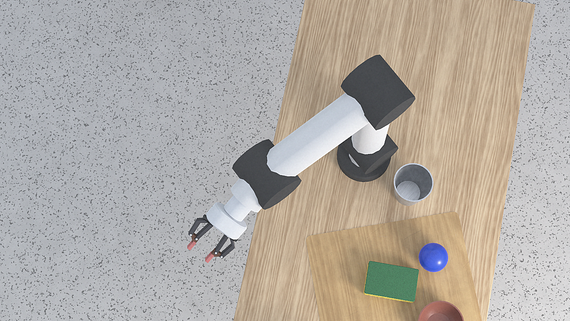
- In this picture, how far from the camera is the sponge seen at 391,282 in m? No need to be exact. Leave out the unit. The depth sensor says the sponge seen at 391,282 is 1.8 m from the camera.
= 1.8
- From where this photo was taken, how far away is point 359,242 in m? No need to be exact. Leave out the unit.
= 1.8
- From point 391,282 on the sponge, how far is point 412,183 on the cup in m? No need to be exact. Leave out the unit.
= 0.2
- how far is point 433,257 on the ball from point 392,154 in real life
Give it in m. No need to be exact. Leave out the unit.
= 0.2
